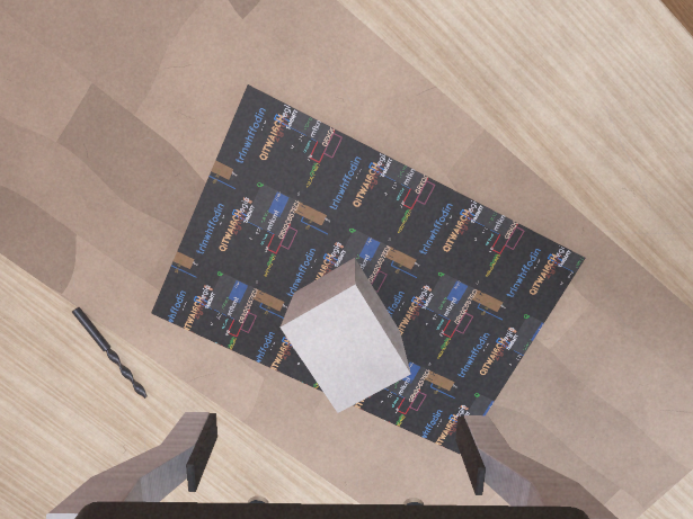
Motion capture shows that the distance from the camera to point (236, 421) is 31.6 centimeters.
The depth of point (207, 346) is 30.3 centimeters.
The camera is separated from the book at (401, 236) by 27.4 centimeters.
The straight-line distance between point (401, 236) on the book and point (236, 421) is 16.6 centimeters.
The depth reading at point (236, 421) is 31.6 centimeters.
